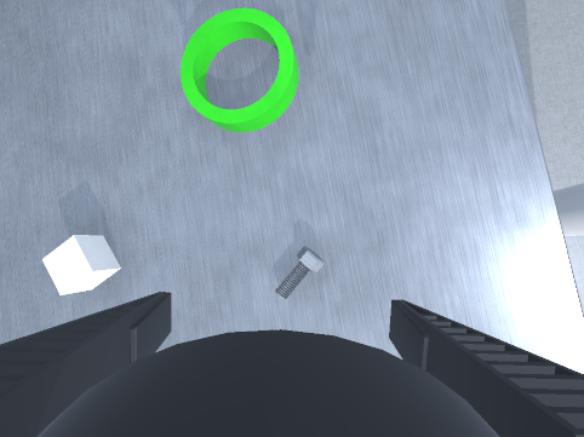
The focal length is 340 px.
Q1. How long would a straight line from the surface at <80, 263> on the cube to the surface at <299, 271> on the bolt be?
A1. Somewhere around 182 mm.

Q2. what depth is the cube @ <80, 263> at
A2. Around 287 mm.

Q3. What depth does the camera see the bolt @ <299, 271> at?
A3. The bolt @ <299, 271> sits about 272 mm away.

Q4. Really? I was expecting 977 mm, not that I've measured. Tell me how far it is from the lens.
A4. The bolt @ <299, 271> sits about 272 mm away.

